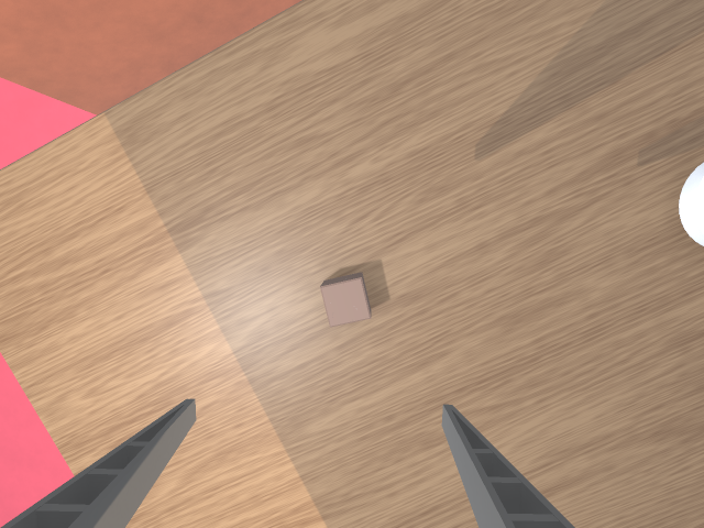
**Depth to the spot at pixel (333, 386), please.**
0.386 m

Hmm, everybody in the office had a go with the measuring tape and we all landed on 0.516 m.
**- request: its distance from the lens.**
0.516 m

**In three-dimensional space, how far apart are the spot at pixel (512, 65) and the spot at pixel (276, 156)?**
0.31 m

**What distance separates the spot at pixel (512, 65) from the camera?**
0.461 m

